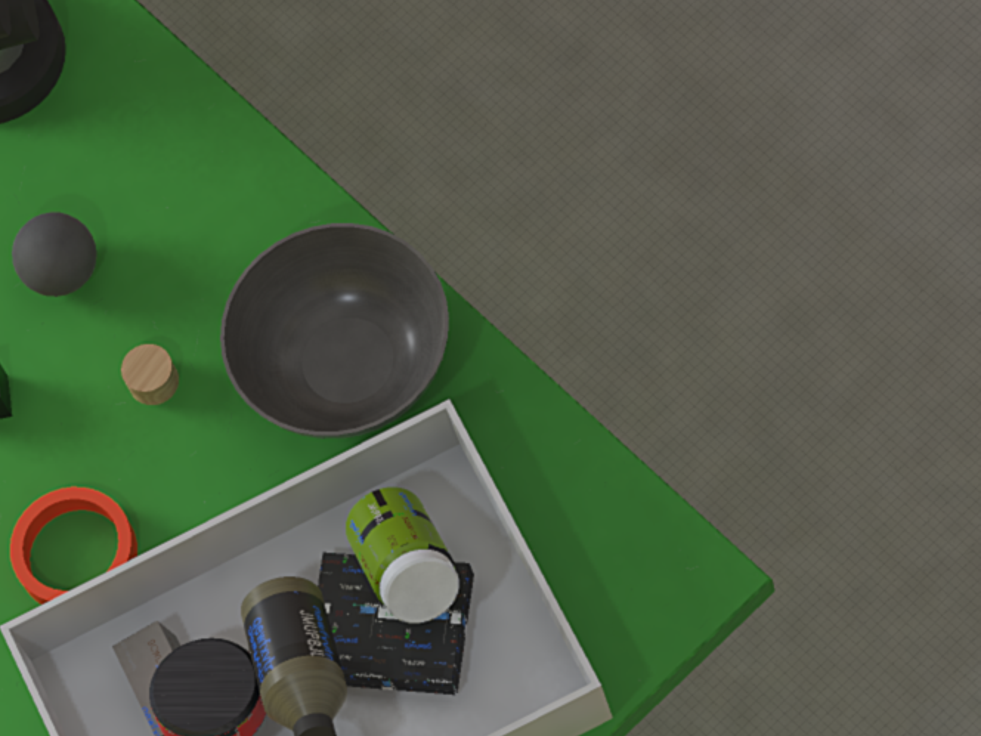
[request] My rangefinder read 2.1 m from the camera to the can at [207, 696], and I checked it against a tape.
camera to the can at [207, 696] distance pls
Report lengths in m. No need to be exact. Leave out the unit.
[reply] 2.1
